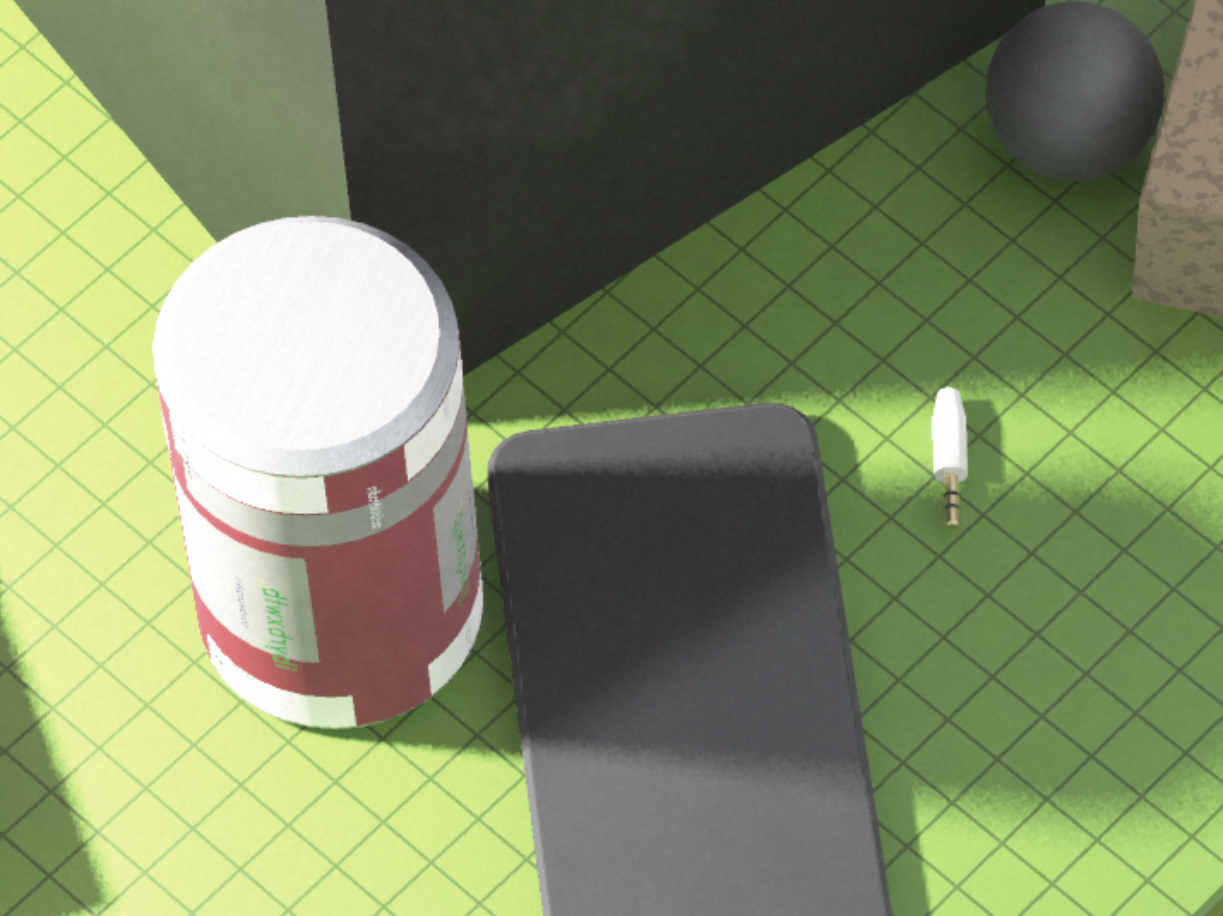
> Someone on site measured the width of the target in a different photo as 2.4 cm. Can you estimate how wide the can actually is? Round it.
around 6 cm
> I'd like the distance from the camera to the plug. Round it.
around 153 cm
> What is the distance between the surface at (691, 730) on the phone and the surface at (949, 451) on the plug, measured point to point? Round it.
around 10 cm
